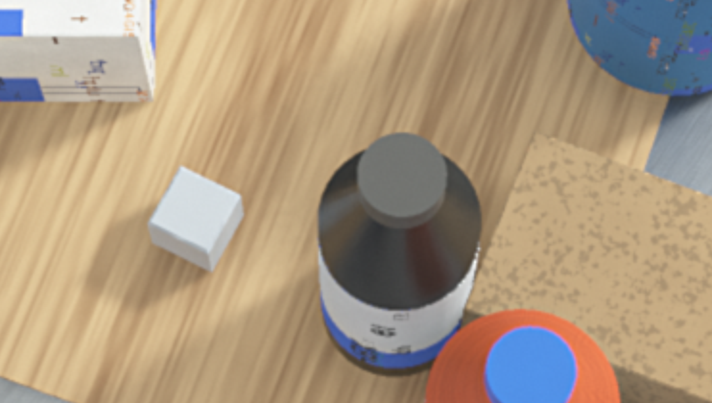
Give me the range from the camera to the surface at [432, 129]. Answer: ~977 mm
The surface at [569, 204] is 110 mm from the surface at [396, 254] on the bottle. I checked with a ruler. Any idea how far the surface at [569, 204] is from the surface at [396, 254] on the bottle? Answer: 110 mm
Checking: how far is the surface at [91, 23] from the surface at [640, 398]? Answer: ~257 mm
